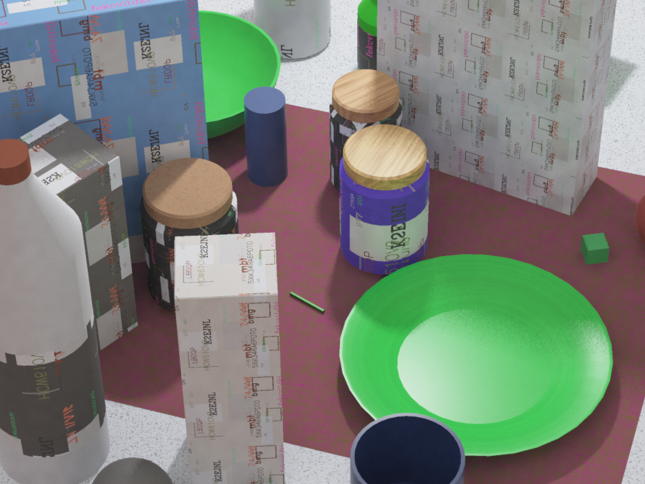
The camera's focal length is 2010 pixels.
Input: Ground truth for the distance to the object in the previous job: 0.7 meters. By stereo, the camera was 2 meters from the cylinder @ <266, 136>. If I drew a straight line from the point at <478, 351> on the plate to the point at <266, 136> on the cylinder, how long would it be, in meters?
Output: 0.3
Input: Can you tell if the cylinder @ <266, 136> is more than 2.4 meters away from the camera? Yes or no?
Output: No.
